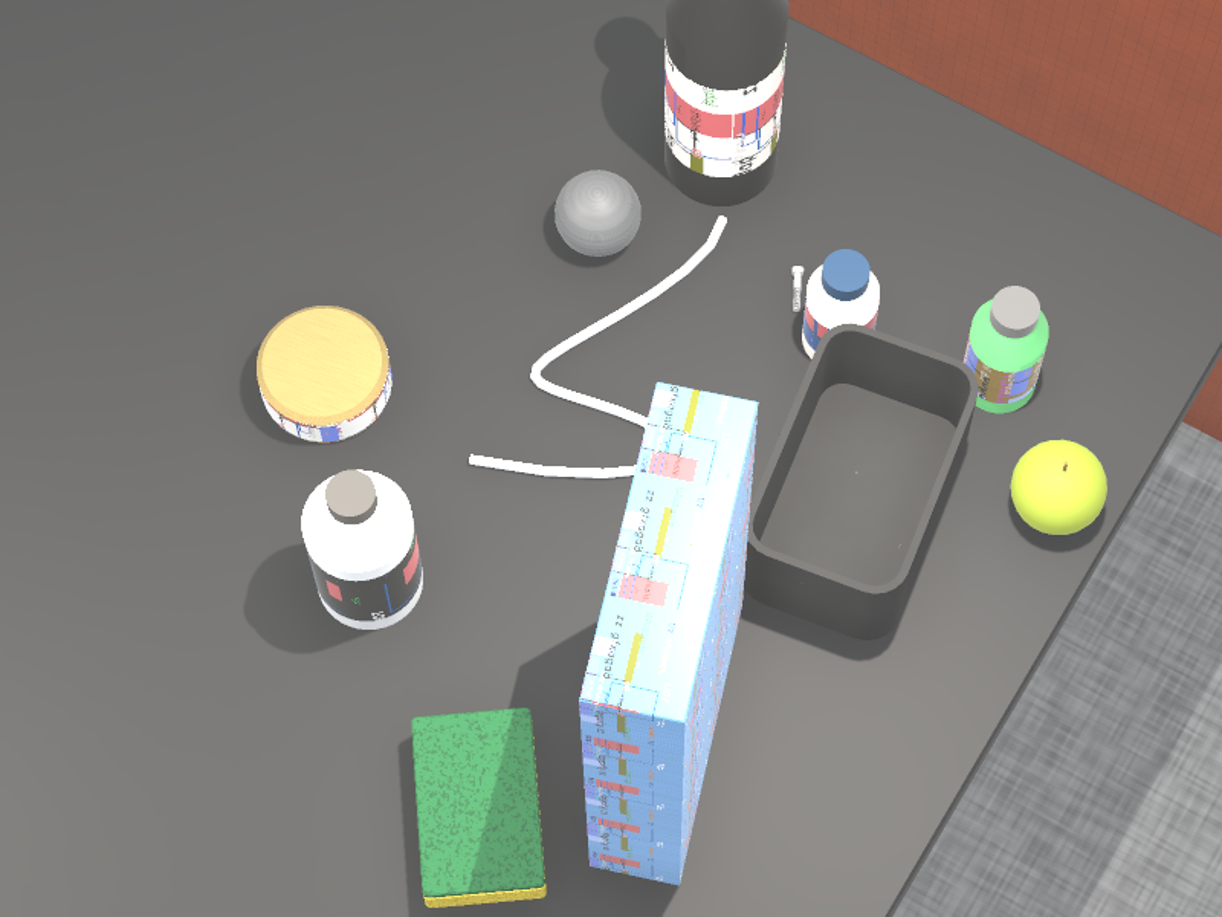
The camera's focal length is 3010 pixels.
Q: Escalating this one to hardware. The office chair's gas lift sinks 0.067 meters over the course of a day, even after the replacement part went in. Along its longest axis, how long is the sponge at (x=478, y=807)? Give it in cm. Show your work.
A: Distance ≈ 181.8 cm
Edges: (469, 712), (485, 902)
Size in the image = √((485 - 469)² + (902 - 712)²) = 191 px
Physical size = distance × size in the image / focal length = 181.8 × 191 / 3010 = 11.5 cm
